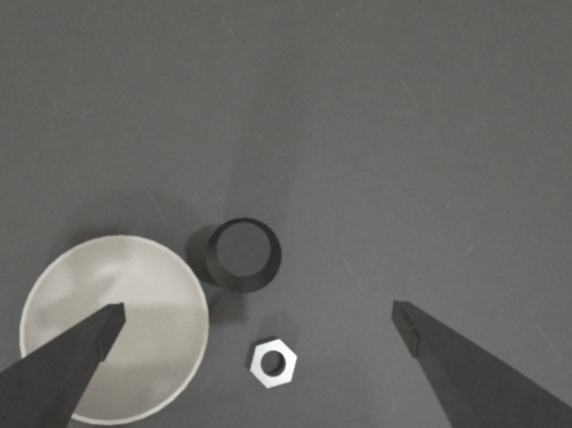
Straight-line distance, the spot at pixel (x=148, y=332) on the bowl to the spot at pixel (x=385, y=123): 275 millimeters.
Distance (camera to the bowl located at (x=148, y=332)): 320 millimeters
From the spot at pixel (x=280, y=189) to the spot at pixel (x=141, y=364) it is 182 millimeters.
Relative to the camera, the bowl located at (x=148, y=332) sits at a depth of 320 millimeters.
